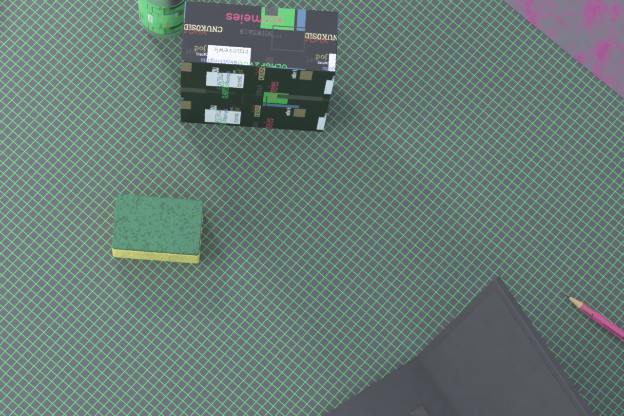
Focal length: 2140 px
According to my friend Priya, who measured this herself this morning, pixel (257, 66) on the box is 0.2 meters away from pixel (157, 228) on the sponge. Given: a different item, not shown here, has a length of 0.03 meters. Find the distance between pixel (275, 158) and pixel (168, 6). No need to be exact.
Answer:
about 0.2 meters
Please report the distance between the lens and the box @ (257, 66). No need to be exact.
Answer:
about 1.9 meters
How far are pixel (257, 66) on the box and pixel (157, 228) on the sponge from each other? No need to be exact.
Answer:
0.2 meters
